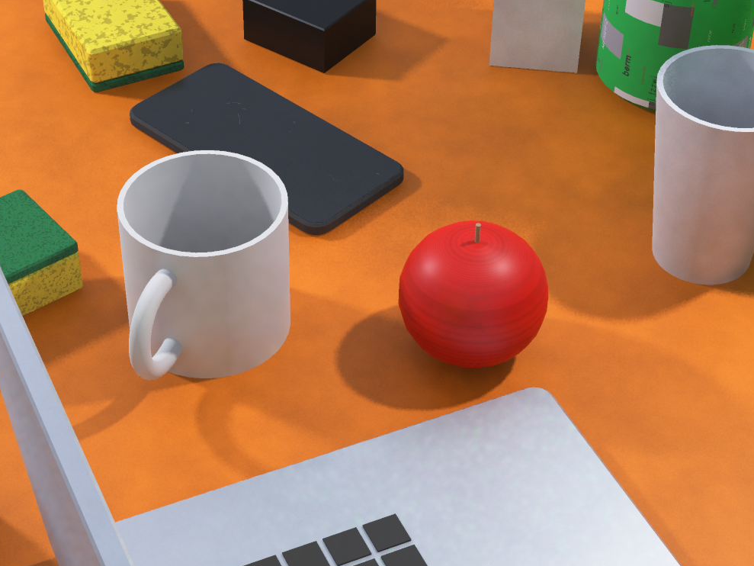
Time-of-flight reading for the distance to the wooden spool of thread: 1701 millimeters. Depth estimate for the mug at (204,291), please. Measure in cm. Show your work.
Real size ≈ 7.9 cm
Edges: (122, 267), (288, 261)
Size in the image = √((288 − 122)² + (267 − 261)²) = 166 px
Focal length ≈ 1680 px
Distance = focal length × real size ÷ size in the image = 1680 × 7.9 ÷ 166 = 80.0 cm
